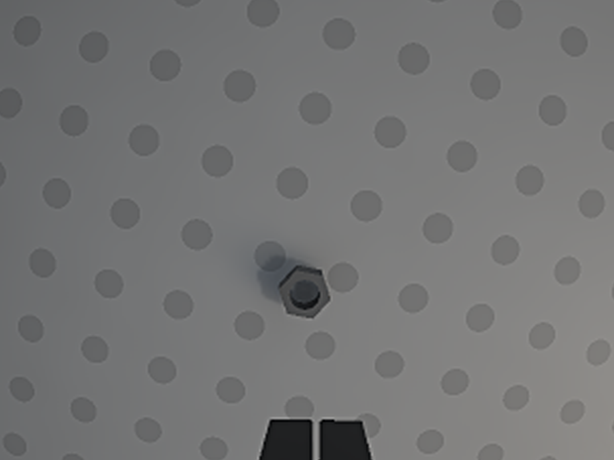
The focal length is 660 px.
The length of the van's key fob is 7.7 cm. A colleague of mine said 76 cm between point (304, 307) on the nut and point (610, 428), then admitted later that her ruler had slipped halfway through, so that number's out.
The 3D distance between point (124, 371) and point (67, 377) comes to 2.4 cm.
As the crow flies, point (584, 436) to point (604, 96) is 14 cm.
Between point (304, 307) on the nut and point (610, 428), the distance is 14.3 cm.
